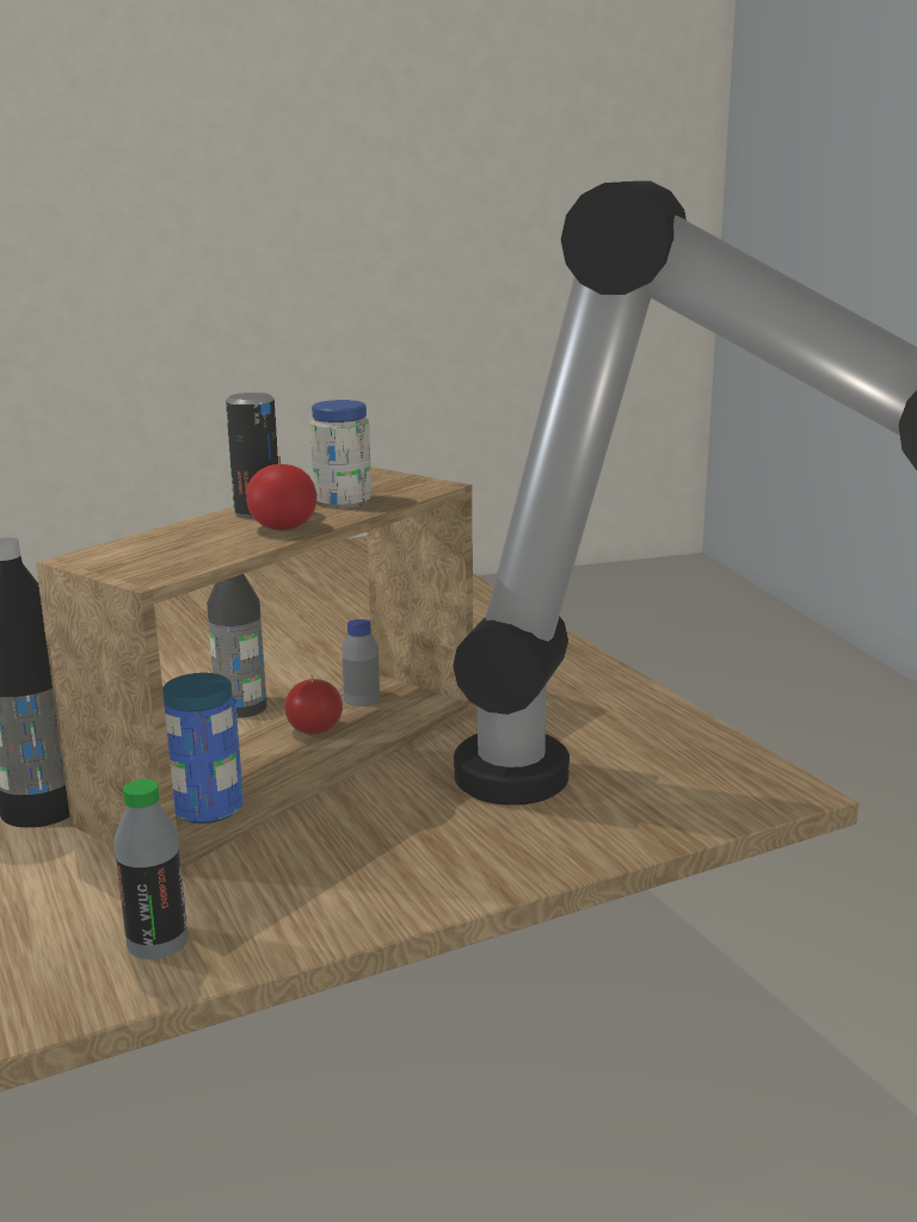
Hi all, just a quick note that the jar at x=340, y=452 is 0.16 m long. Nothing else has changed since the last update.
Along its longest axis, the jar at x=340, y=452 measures 0.16 m.
